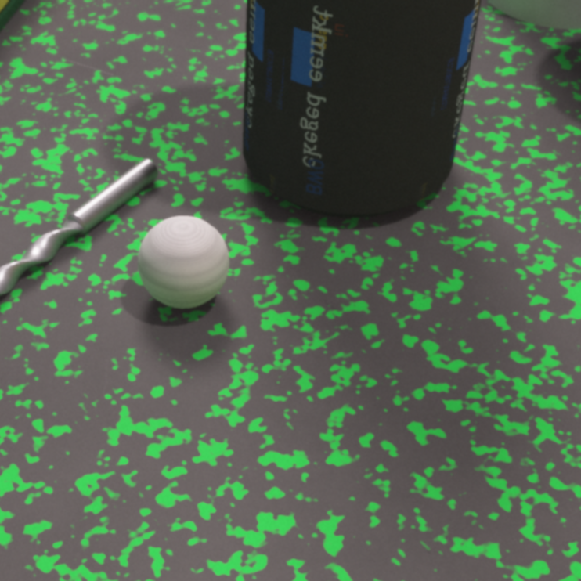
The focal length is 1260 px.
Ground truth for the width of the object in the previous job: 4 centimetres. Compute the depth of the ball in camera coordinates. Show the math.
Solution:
Actual size ≈ 2.5 cm
Endpoints: (138, 262), (229, 262)
Size in pixels = 229 - 138 = 91 px
Depth = focal length × actual size / size in pixels = 1260 × 2.5 / 91 = 34.6 cm
